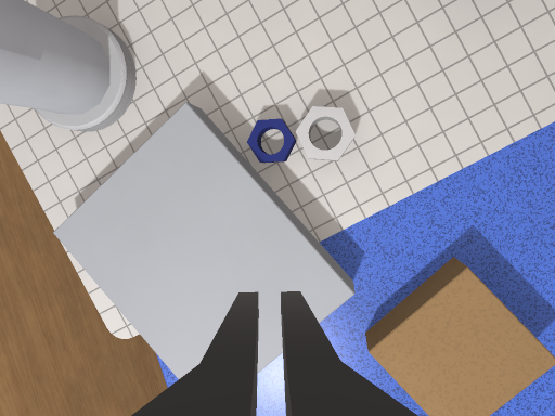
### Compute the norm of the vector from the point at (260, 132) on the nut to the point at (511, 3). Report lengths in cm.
~20 cm

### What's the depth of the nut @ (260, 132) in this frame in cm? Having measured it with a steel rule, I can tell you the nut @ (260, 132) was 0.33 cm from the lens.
Roughly 34 cm. The 0.33 cm figure must have the wrong number or unit.

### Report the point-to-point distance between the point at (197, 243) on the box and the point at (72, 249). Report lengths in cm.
Roughly 10 cm in a straight line.

